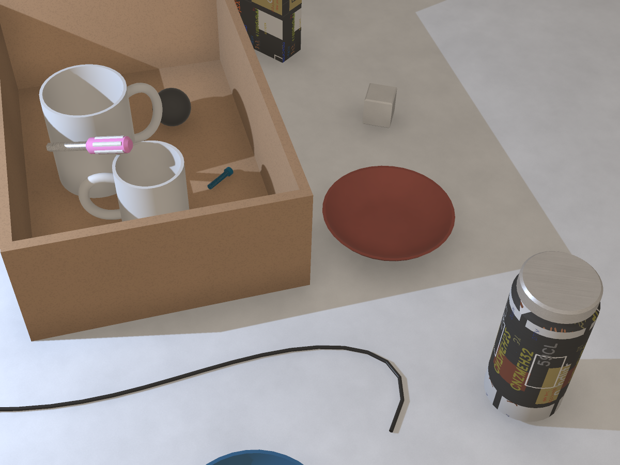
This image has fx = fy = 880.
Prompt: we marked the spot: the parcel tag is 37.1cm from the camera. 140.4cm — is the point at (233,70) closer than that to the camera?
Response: Yes

